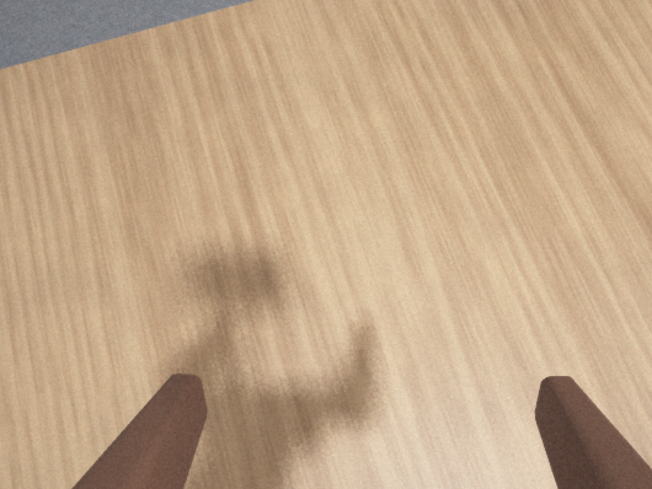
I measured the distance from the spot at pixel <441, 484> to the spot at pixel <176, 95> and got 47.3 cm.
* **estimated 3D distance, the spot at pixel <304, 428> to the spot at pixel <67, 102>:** 42.6 cm
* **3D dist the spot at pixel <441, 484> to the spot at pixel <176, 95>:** 47.3 cm
